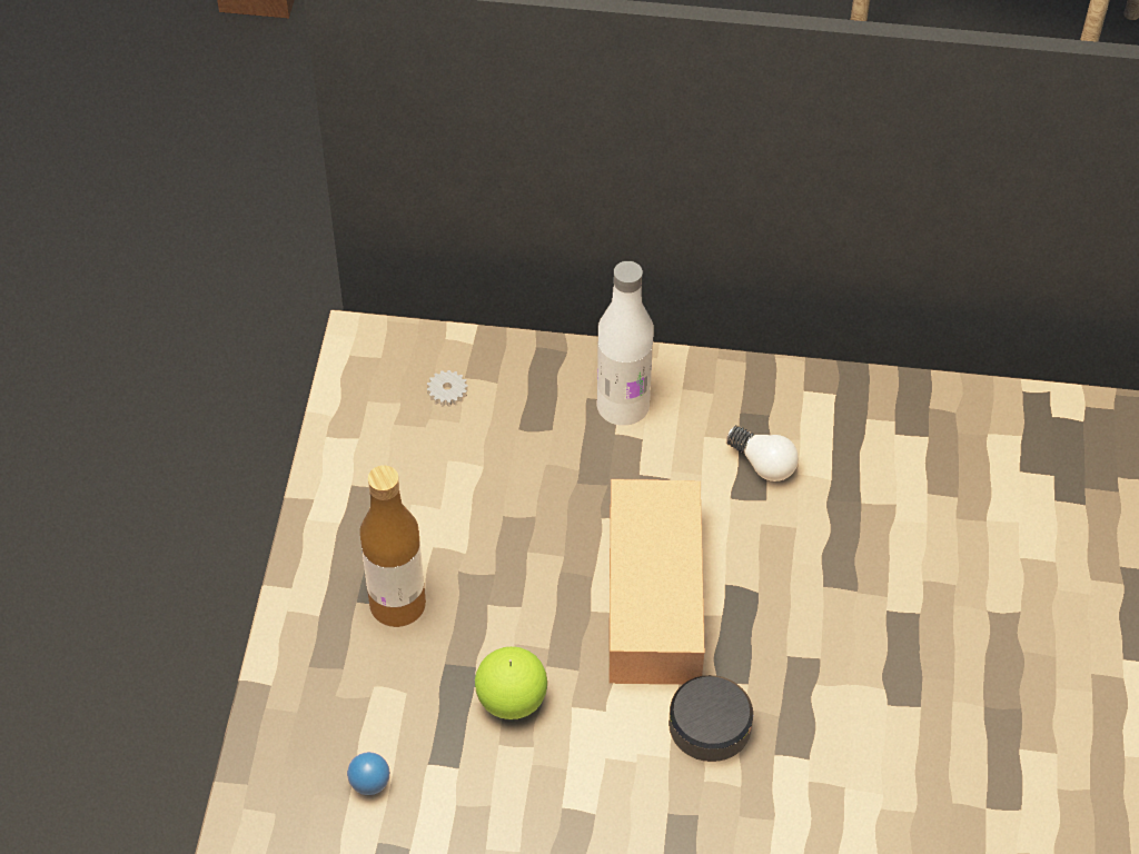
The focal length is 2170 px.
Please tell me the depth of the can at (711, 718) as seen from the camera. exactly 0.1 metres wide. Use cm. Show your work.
Physical size = 10.0 cm (as stated)
Opposite edges: (669, 718), (752, 718)
Size in the image = 752 − 669 = 83 px
Distance = focal length × physical size / size in the image = 2170 × 10.0 / 83 = 261.4 cm
